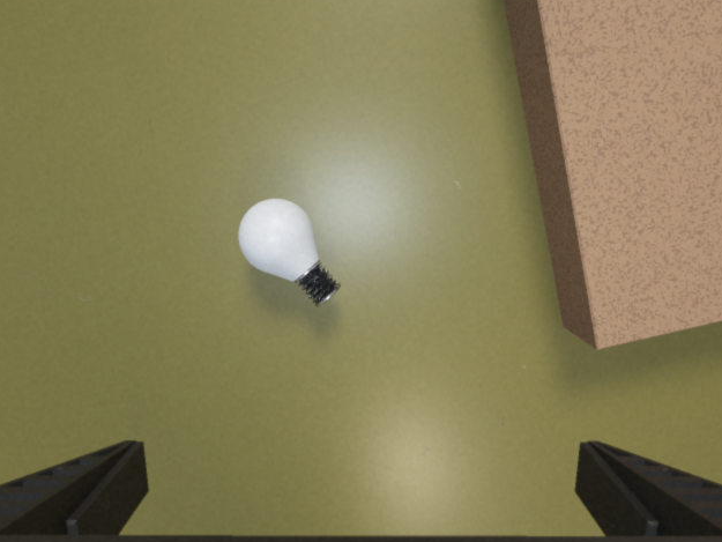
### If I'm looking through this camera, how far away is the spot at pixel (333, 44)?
21.7 cm

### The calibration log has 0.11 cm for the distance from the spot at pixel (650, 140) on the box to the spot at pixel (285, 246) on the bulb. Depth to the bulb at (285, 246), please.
20 cm

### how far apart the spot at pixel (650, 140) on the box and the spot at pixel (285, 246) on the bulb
It looks closer to 16 cm, so I'd double-check that 0.11 cm.

